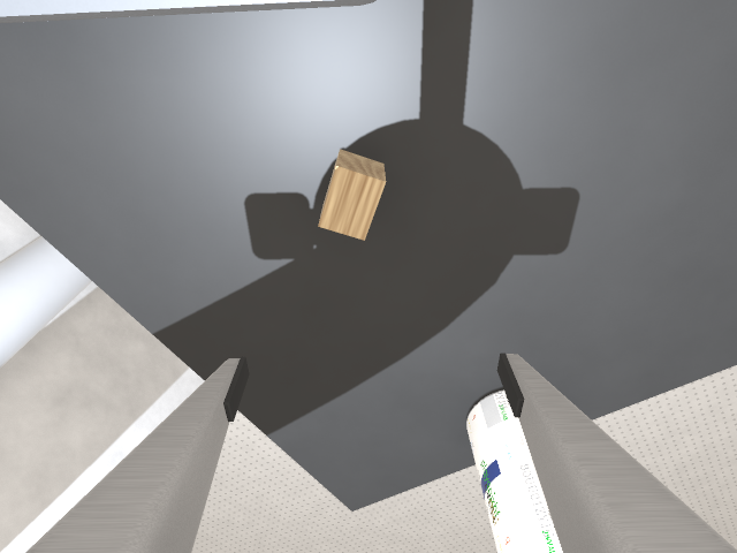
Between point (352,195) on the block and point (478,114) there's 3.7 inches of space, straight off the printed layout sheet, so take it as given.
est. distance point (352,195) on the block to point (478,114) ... 3.7 inches
